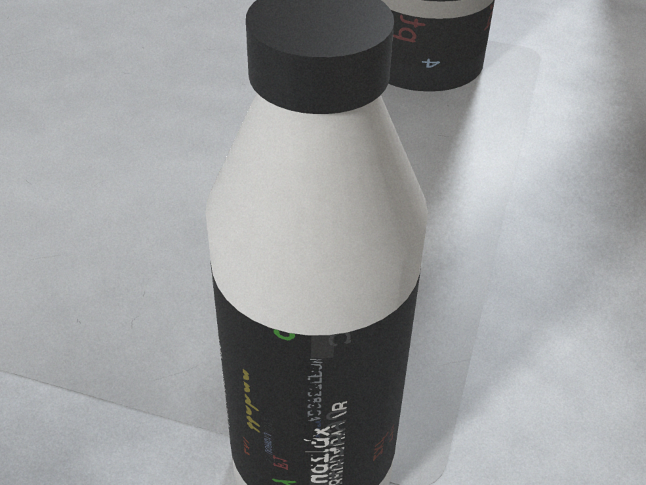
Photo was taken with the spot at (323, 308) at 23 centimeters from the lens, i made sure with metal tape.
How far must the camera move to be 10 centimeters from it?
13 centimeters.
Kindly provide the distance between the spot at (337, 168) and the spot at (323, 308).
4.1 centimeters.
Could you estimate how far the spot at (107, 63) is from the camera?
56.4 centimeters.
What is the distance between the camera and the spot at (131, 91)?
54.1 centimeters.
